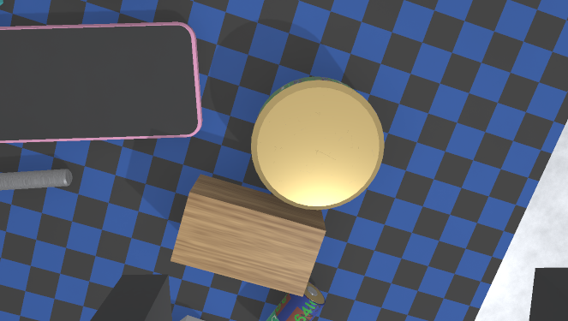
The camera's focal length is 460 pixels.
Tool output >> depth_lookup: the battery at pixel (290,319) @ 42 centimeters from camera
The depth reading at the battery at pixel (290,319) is 42 centimeters.
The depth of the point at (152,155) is 41 centimeters.
